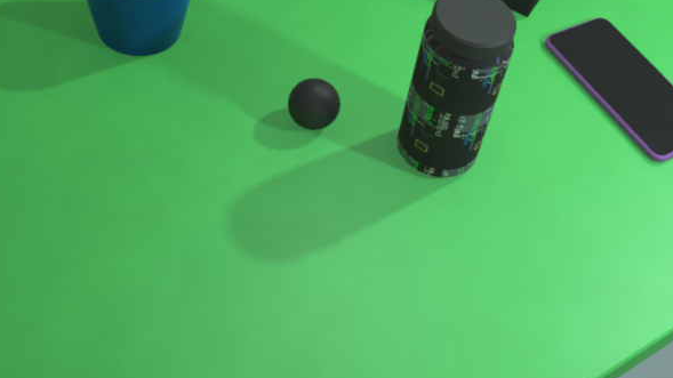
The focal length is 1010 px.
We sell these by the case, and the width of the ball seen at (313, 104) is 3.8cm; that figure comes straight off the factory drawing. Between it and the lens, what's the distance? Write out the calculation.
Real span ≈ 3.8 cm (as stated)
Edges: (288, 103), (339, 103)
Apparent span = 339 - 288 = 51 px
Distance from the camera = focal length × real span / apparent span = 1010 × 3.8 / 51 = 75.3 cm
